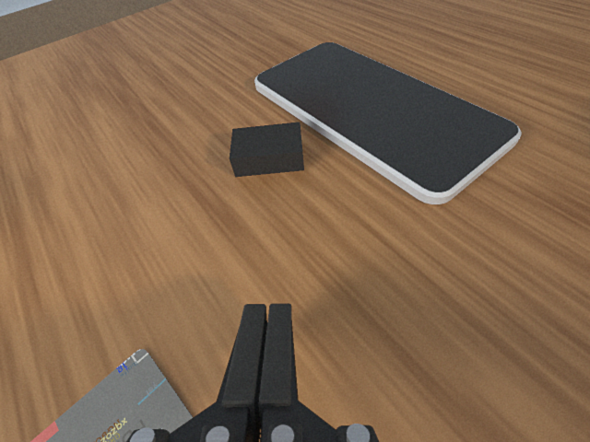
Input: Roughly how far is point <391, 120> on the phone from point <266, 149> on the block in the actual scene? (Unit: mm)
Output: 75 millimeters
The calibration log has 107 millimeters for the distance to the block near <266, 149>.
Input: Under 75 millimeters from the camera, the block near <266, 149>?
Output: nope
